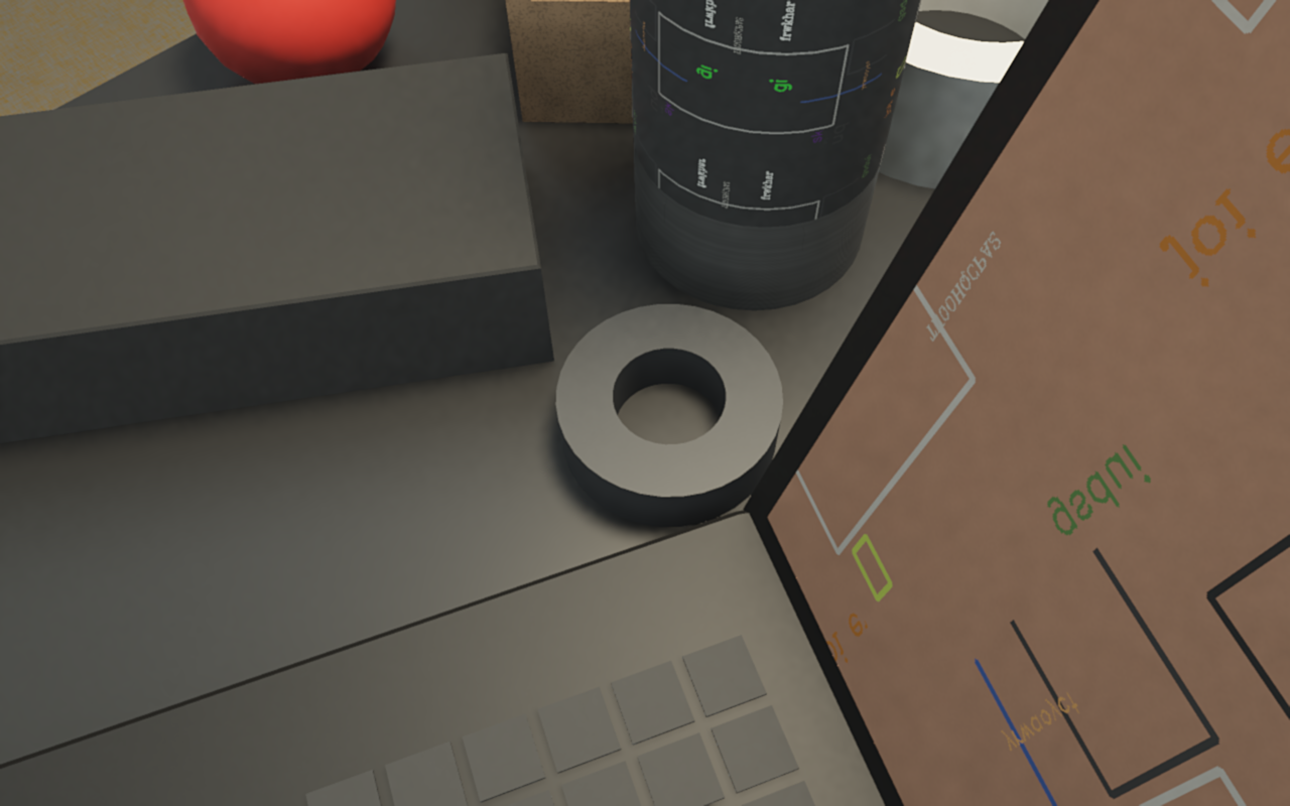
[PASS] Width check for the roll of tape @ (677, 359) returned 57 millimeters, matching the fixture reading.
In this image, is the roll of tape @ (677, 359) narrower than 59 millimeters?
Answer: Yes.
